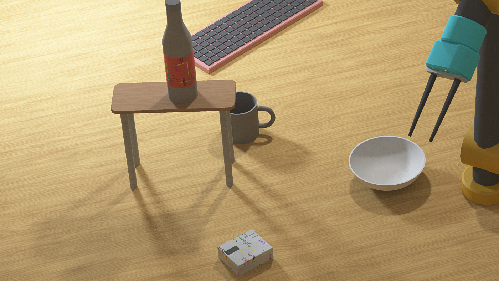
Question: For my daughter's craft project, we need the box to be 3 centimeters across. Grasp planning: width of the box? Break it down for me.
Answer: Depth ~ 349.9 cm
Opposite edges: (225, 263), (265, 241)
Apparent size = sqrt((265 - 225)**2 + (263 - 241)**2) = 46 px
Focal length ~ 1780 px
Real size = depth * apparent size / focal length = 349.9 * 46 / 1780 = 9.0 cm
